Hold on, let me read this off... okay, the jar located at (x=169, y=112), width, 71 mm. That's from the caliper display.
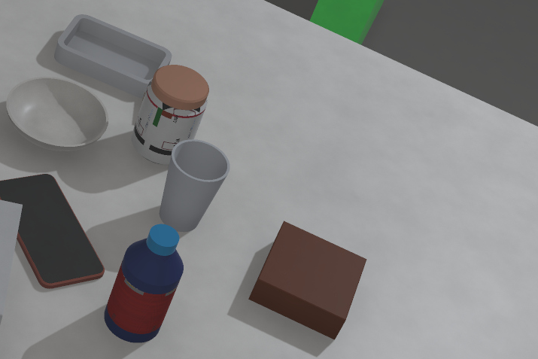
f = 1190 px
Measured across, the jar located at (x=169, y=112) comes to 71 mm.
